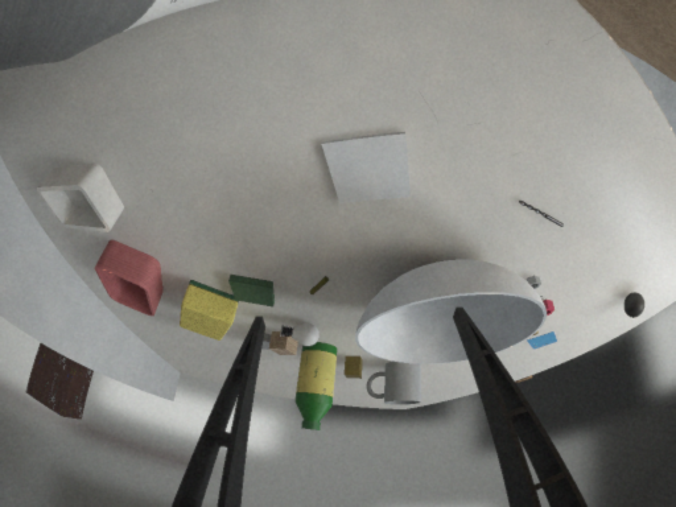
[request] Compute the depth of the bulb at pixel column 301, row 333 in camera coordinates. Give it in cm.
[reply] 36.5cm.
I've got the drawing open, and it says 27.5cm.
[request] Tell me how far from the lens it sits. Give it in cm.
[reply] 27.5cm.
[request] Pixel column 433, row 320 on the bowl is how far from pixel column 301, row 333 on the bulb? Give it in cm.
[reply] 12.9cm.
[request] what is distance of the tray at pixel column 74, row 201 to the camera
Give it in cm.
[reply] 15.6cm.
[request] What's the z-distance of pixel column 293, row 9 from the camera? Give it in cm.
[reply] 7.3cm.
